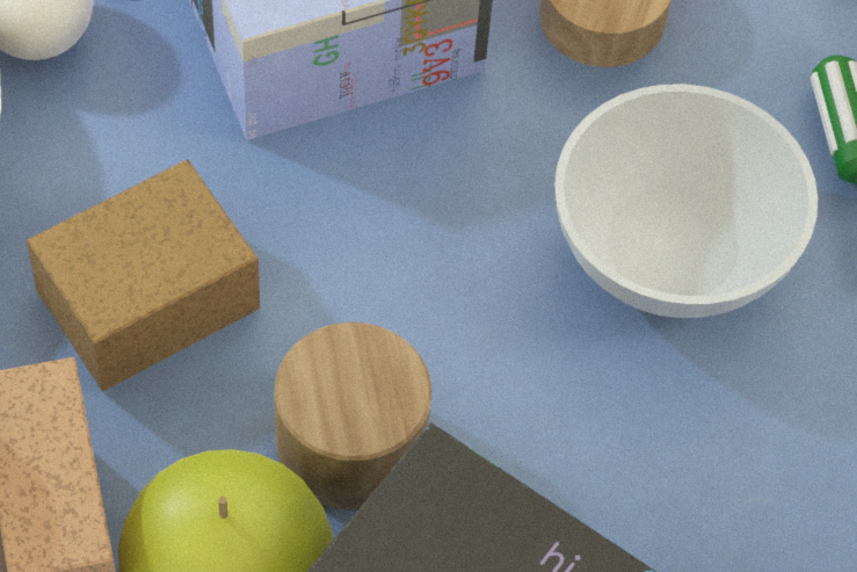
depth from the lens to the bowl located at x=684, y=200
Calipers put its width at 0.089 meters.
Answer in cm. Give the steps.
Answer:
Physical size = 8.9 cm (given)
Opposite edges: (557, 201), (816, 201)
Size in pixels = 816 − 557 = 259 px
Focal length ≈ 2350 px
Distance = focal length × physical size / size in pixels = 2350 × 8.9 / 259 = 80.8 cm
